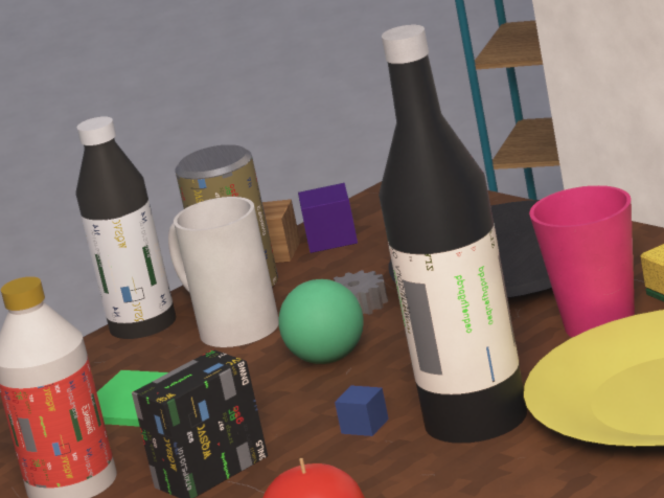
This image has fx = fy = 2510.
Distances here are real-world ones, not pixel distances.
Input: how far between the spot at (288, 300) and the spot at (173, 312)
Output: approx. 0.18 m
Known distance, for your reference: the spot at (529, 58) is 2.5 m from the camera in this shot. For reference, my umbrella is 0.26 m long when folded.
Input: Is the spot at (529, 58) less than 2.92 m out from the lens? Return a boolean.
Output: true
